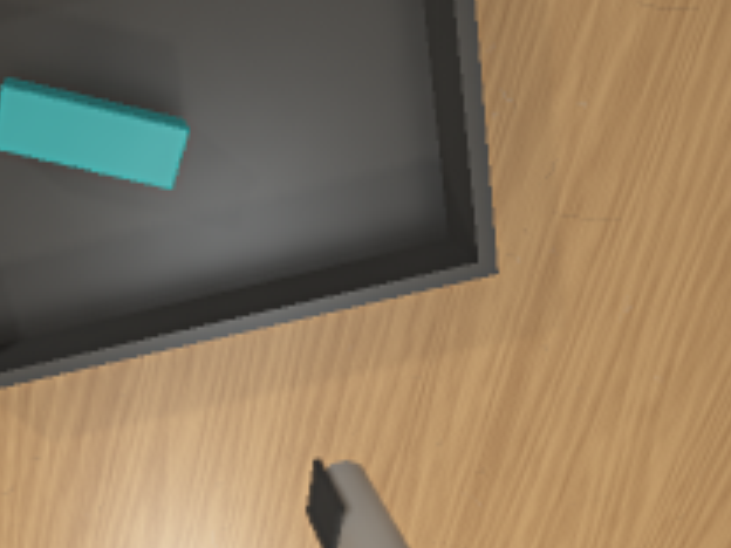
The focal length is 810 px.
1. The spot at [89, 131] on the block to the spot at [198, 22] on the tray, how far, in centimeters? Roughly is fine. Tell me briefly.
Around 5 centimetres, point to point.
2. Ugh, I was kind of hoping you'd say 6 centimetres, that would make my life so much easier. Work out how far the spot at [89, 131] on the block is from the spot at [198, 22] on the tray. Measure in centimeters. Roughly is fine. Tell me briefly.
Around 5 centimetres, point to point.
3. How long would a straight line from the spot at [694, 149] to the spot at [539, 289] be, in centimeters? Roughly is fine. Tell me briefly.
About 7 centimetres apart.
